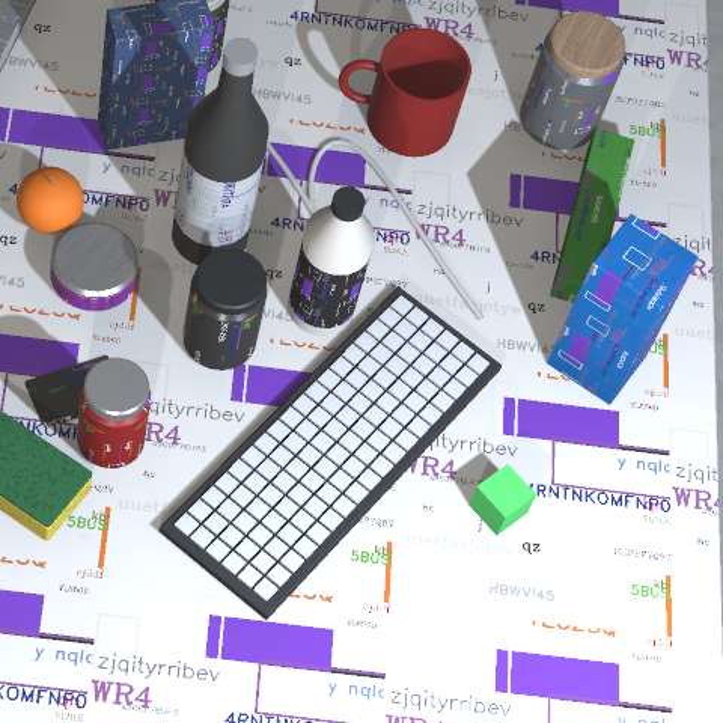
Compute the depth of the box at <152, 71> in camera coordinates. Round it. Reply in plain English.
The camera is separated from the box at <152, 71> by 7ft.
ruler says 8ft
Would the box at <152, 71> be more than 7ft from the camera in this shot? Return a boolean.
true
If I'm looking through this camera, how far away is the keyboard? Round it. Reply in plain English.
Along the camera's viewing axis, the keyboard is 8ft out.
